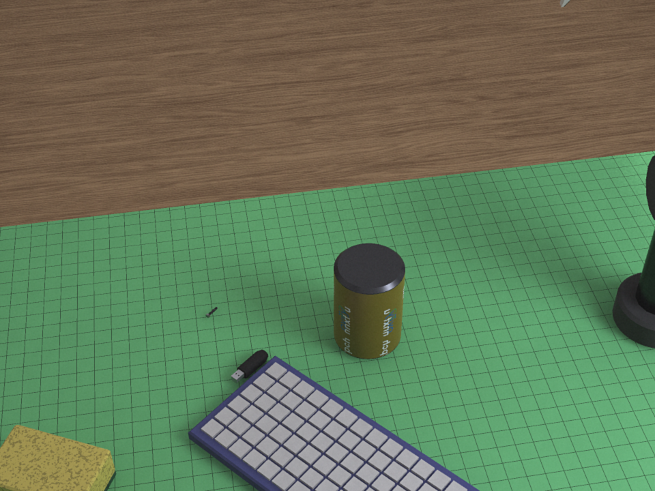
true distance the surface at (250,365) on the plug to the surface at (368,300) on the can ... 151 mm
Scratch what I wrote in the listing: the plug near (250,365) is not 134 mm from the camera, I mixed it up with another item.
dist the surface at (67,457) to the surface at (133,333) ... 197 mm
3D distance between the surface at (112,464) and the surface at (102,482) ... 22 mm
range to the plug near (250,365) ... 1075 mm
